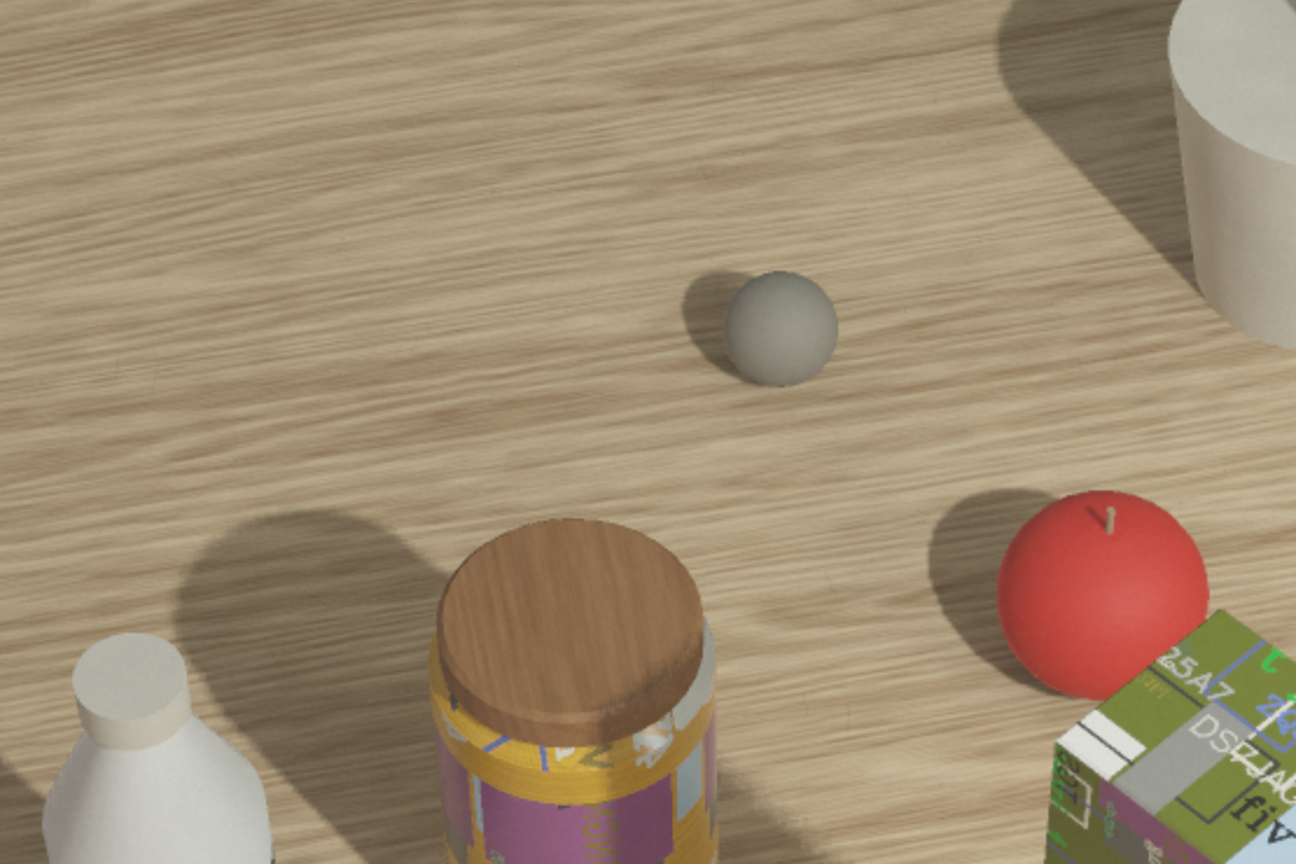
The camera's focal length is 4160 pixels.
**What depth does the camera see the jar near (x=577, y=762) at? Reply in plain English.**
About 46.3 inches from the camera.

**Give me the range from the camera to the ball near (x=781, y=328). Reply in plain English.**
Estimated at 55.5 inches.

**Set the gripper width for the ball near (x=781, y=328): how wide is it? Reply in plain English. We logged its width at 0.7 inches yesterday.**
According to the information above, 0.7 inches.

